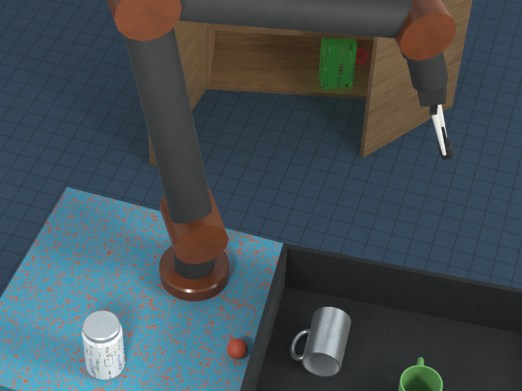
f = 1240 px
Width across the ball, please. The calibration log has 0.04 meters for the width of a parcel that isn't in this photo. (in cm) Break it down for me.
Depth: about 231.3 cm
Opposite edges: (229, 355), (244, 341)
Size in the image = sqrt((244 - 229)^2 + (355 - 341)^2) = 21 px
Physical size = depth * size in the image / focal length = 231.3 * 21 / 1240 = 3.9 cm
